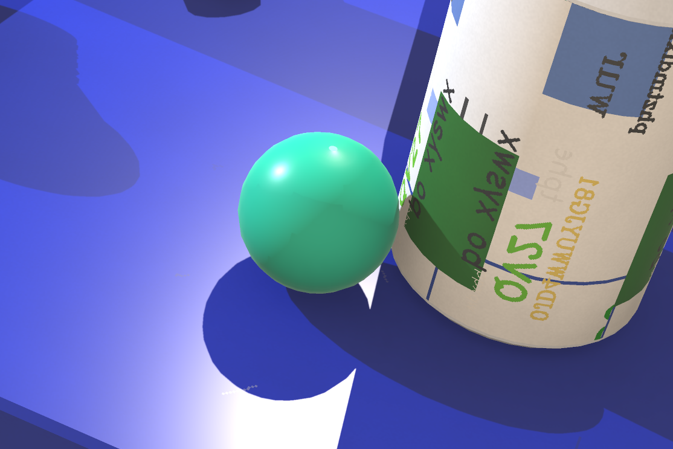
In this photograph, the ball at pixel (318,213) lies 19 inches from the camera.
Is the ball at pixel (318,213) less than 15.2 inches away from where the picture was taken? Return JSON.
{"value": false}
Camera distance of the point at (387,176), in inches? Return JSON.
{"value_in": 19.8}
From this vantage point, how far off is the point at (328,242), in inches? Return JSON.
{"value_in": 19.1}
